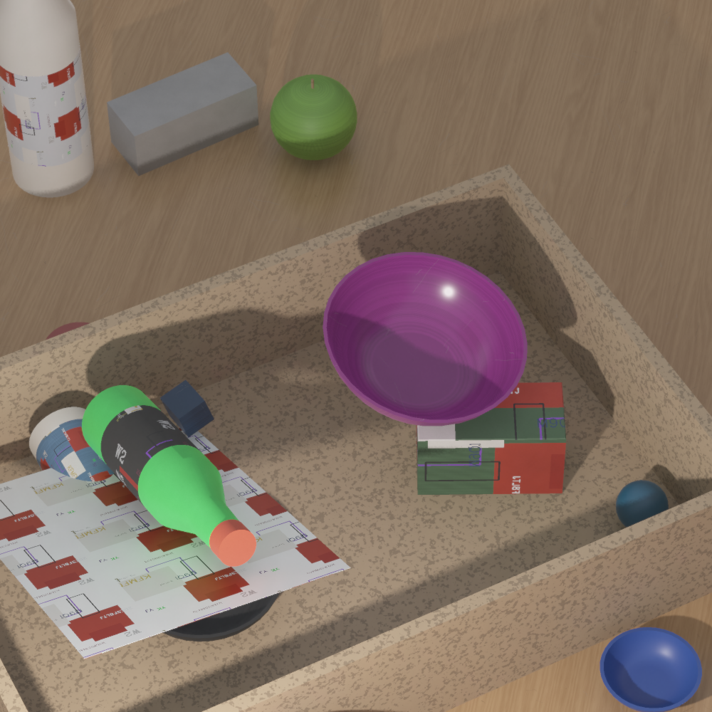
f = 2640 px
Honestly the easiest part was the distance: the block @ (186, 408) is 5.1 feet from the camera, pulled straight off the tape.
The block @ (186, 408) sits 5.1 feet from the camera.
